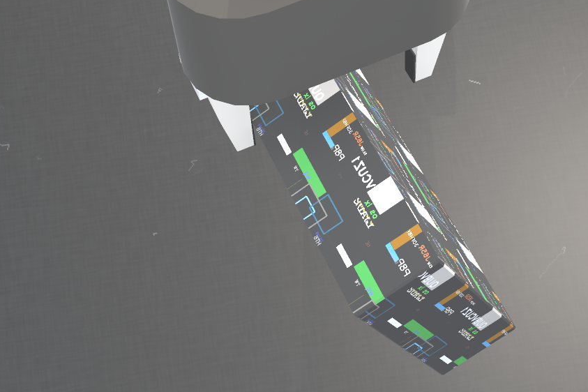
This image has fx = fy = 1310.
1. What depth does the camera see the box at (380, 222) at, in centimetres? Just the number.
47.2
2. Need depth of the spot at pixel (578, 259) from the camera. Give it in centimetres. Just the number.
70.9
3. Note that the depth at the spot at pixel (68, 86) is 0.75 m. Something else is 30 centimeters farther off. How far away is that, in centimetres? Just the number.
105
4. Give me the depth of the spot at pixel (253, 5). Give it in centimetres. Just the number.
43.3
